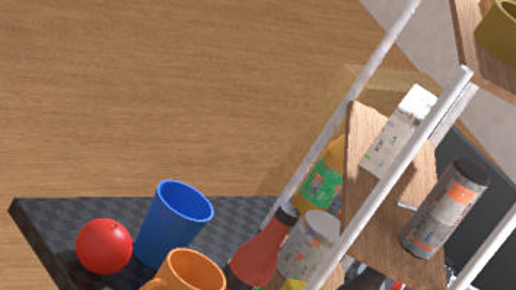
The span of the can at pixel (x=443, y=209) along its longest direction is 0.14 meters.
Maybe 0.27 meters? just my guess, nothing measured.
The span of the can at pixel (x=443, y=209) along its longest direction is 0.14 meters.
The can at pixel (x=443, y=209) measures 0.05 meters across.
